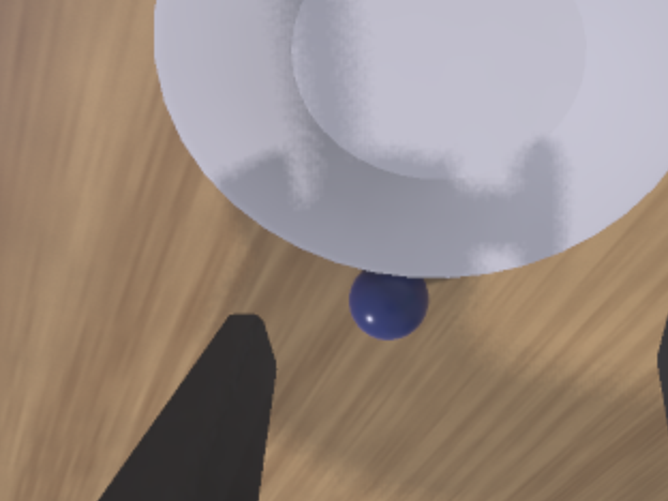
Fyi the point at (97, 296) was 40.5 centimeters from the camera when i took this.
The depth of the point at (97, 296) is 40.5 centimeters.
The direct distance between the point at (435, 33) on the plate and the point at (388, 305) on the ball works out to 12.7 centimeters.
